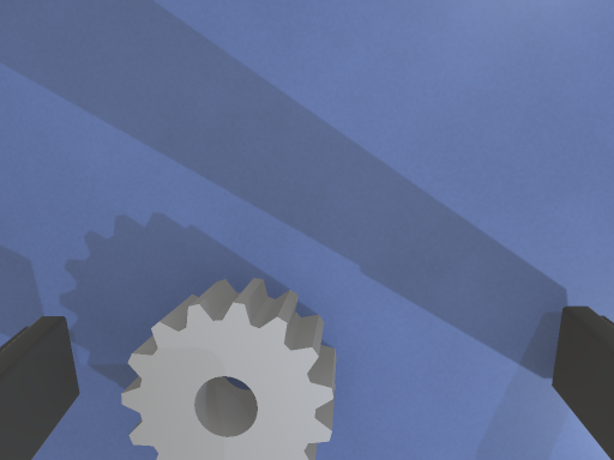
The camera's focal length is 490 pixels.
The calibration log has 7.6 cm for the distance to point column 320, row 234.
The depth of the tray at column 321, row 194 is 7.5 cm.
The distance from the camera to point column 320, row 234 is 7.6 cm.
